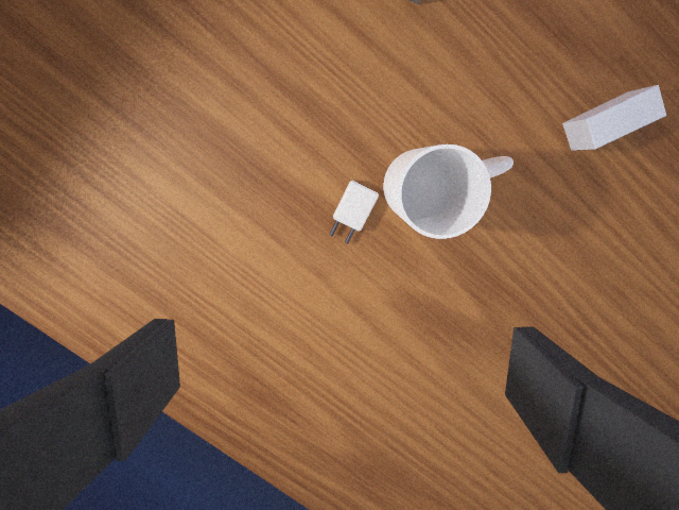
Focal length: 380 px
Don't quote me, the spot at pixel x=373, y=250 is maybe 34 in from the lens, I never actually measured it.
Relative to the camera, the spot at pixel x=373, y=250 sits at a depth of 16.9 in.
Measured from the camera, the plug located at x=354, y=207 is 15.9 in away.
